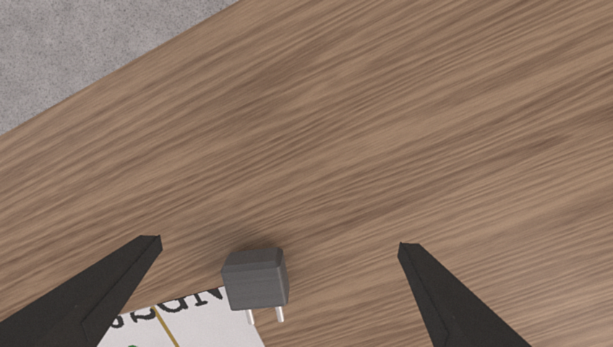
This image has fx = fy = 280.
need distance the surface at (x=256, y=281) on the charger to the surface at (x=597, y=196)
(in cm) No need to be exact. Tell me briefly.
~20cm
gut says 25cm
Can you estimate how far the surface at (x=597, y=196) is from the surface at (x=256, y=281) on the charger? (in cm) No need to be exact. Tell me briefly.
I get 20cm.
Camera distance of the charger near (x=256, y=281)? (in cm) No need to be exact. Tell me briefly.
15cm, roughly.
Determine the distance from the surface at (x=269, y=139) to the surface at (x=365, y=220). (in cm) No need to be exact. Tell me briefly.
~7cm
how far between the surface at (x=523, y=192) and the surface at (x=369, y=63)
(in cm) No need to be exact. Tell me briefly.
About 11cm.
